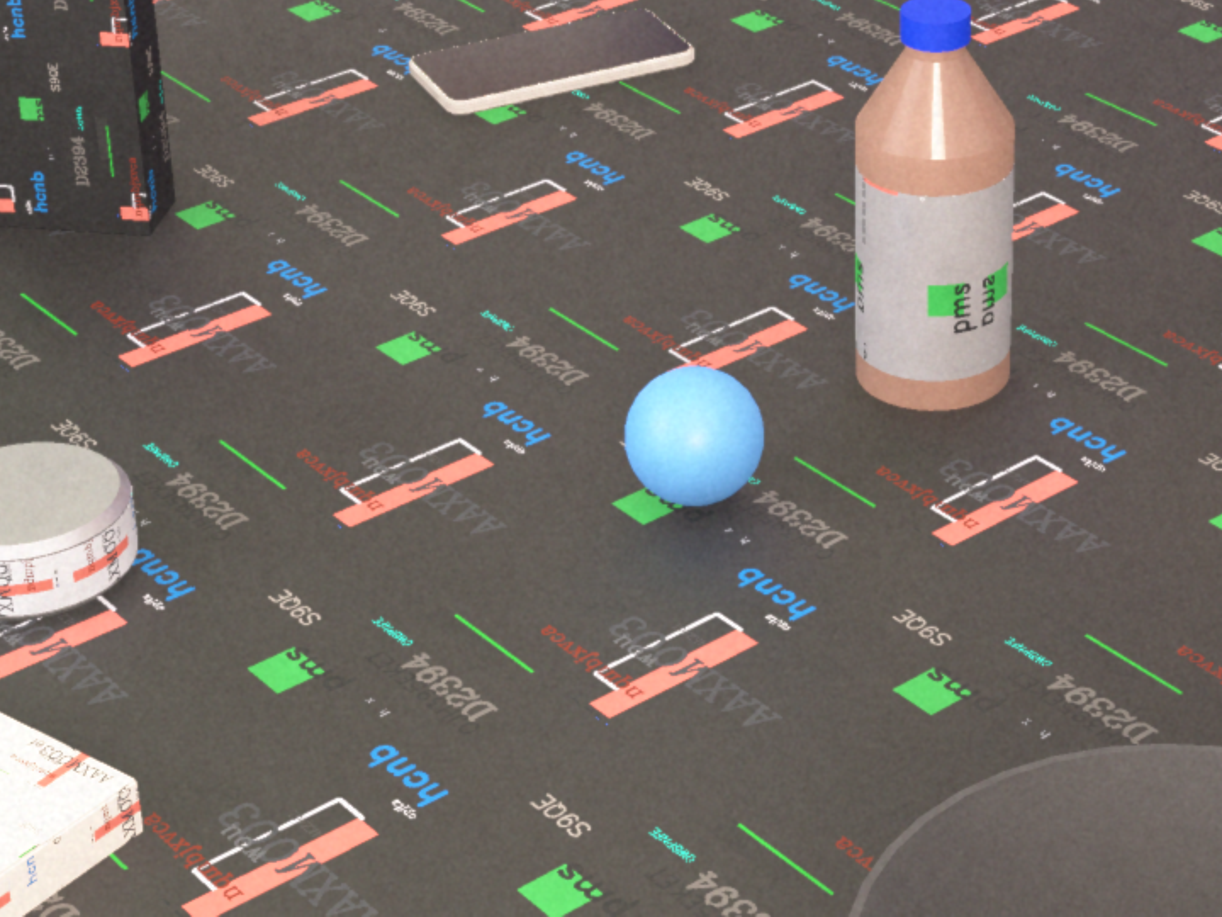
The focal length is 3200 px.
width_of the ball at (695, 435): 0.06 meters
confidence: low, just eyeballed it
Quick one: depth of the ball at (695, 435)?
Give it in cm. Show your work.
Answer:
Actual span ~ 5.6 cm
Endpoints: (625, 436), (762, 436)
Span in the image = 762 - 625 = 137 px
Distance from the camera = focal length * actual span / span in the image = 3200 * 5.6 / 137 = 130.8 cm
